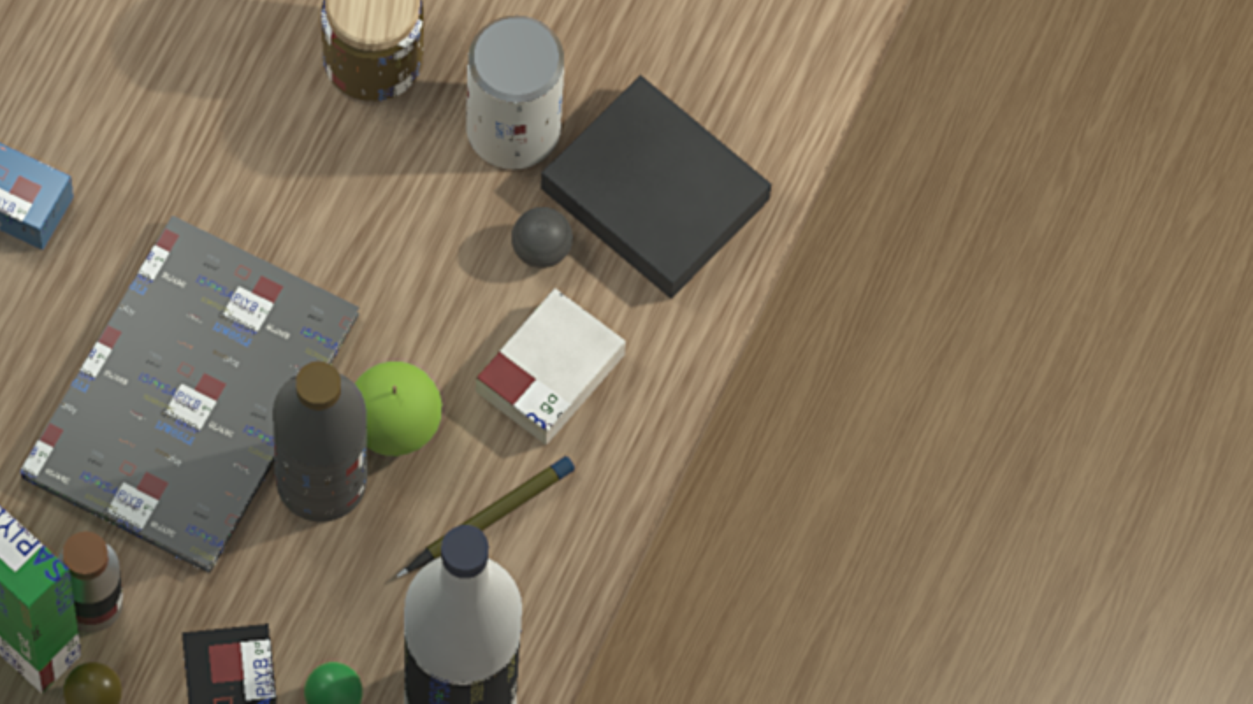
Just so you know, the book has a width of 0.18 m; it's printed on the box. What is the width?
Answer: 0.18 m, going by the figure you gave.
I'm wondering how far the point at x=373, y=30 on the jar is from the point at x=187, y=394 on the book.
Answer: It comes to 0.36 m.
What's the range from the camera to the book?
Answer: The depth is 5.3 m.
